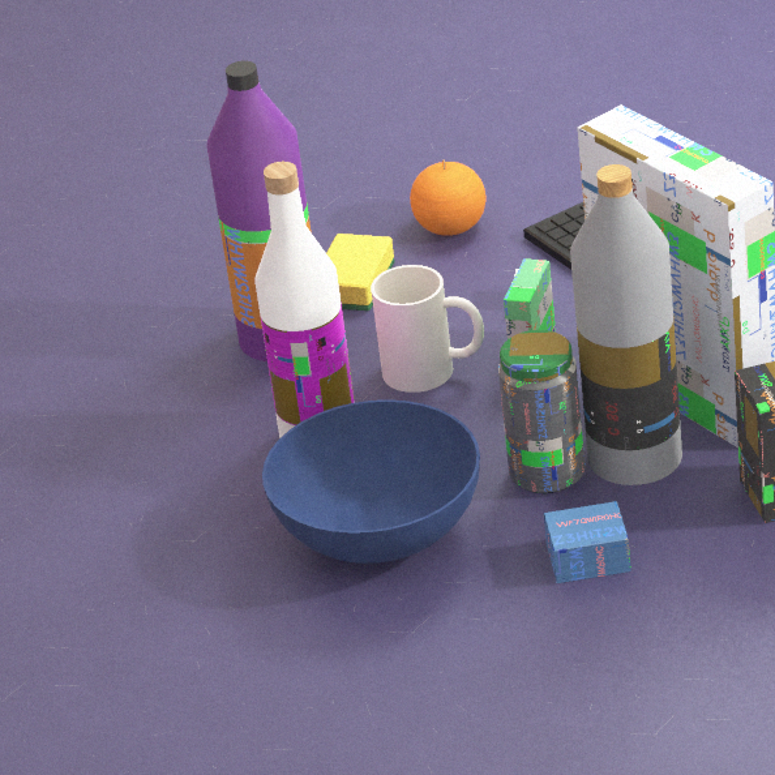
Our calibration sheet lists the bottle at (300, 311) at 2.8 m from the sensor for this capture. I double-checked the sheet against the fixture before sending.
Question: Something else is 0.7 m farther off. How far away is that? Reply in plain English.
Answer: Going by the figure you gave, it's 3.5 m.

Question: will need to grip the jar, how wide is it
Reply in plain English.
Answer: The true width of the jar is 0.07 m.

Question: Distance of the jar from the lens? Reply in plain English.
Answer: The camera is separated from the jar by 2.76 m.

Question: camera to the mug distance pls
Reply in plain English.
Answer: The mug is at a depth of 2.93 m.

